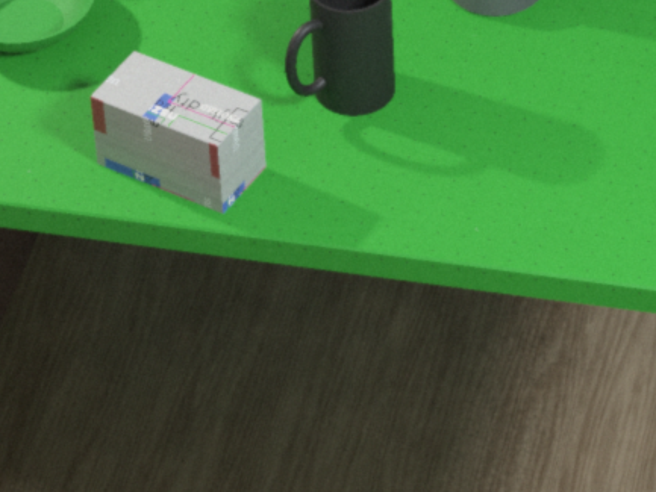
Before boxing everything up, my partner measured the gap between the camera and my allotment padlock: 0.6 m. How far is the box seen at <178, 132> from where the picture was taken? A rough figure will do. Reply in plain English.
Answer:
It's 3.3 m away.
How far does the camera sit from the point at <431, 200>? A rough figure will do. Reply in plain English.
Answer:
It's about 3.3 m away.
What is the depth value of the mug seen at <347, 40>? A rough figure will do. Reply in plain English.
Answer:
That's 3.4 m.
